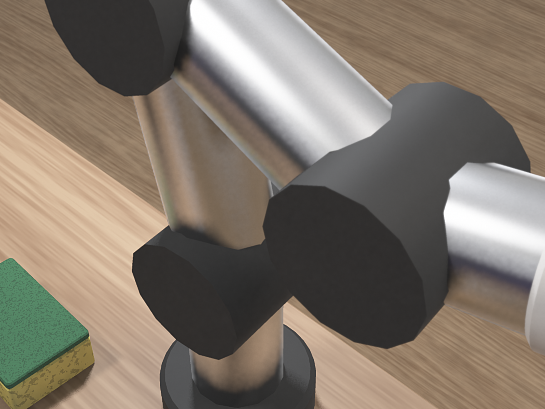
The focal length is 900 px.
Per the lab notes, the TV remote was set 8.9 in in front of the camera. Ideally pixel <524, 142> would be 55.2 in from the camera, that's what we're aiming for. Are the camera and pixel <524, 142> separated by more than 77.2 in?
yes

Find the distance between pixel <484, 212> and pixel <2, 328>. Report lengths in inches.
About 16 in apart.

